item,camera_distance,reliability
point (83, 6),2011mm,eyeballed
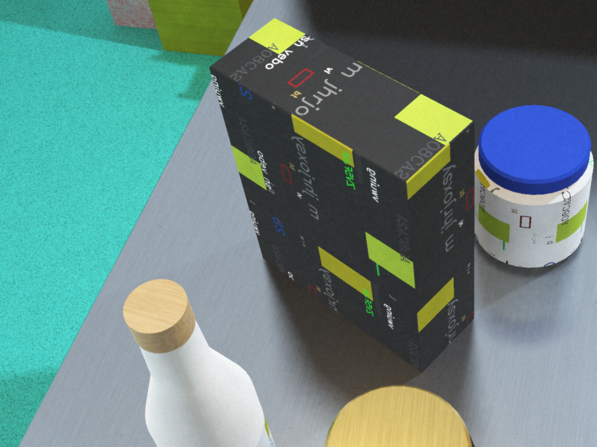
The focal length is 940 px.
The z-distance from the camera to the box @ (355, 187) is 544mm.
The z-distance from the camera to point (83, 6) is 2411mm.
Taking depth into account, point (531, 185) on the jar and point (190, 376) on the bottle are 285mm apart.
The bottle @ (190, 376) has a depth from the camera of 452mm.
